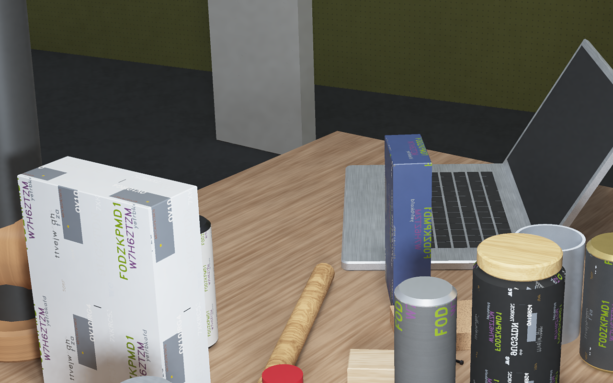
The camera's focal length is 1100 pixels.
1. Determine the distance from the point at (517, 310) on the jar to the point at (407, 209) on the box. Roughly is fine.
9 inches
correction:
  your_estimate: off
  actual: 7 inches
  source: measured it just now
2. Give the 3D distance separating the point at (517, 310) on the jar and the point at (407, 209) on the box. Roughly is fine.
7 inches
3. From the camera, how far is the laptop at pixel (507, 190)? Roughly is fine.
47 inches
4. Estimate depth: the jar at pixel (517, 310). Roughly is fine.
29 inches
